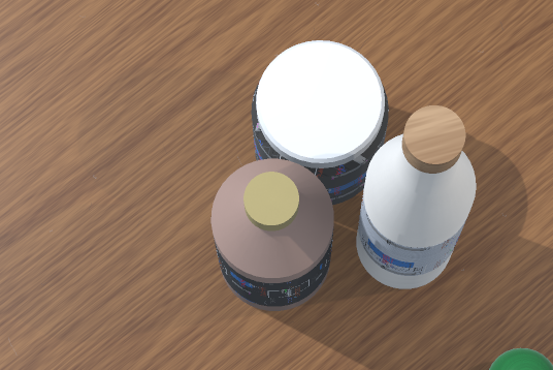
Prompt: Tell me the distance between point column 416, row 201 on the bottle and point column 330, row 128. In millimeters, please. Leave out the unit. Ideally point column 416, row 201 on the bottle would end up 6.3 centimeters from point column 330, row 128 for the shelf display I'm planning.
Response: 106

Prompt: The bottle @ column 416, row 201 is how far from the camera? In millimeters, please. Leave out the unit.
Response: 841

